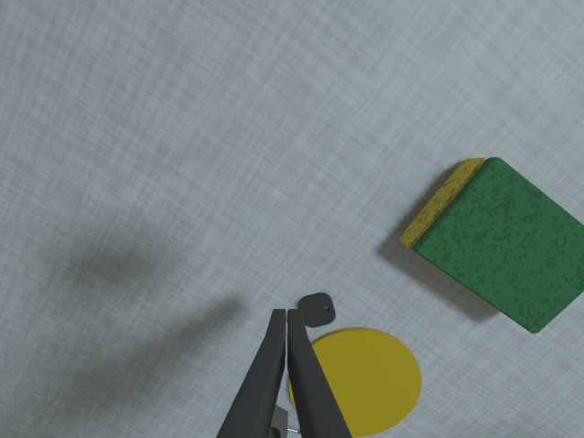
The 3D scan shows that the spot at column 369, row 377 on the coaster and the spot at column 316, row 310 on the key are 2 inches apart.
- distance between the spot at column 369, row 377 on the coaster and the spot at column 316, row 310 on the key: 2 inches
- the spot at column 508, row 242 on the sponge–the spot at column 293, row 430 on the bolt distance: 6 inches
